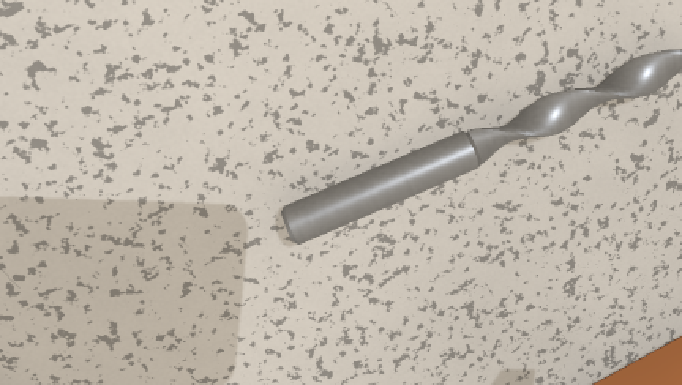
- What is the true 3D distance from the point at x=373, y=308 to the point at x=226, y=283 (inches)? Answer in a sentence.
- The straight-line distance between the point at x=373, y=308 and the point at x=226, y=283 is 1.4in.
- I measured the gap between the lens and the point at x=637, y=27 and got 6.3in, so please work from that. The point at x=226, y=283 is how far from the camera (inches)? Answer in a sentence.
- Measured from the camera, the point at x=226, y=283 is 6.8in away.
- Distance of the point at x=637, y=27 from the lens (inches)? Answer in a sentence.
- Along the camera's viewing axis, the point at x=637, y=27 is 6.3in out.
